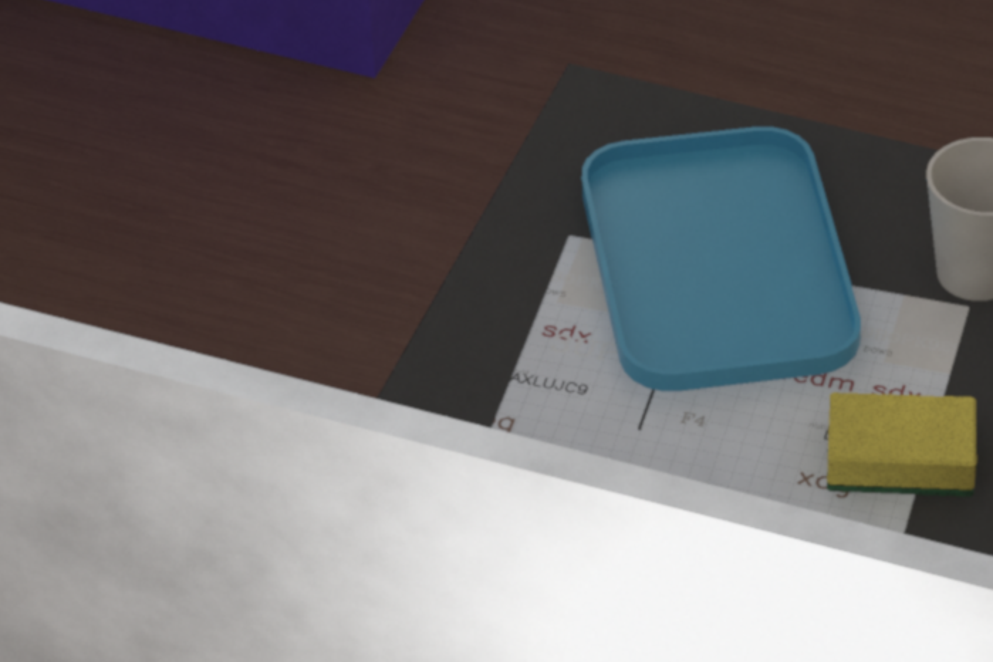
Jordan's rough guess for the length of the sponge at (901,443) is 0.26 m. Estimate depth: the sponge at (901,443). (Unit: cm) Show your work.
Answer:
Real size: about 9.8 cm
Edge pixels: (829, 441), (975, 447)
Size in the image = sqrt((975 - 829)^2 + (447 - 441)^2) = 146 px
Focal length: about 3690 px
Distance = focal length * real size / size in the image = 3690 * 9.8 / 146 = 247.7 cm
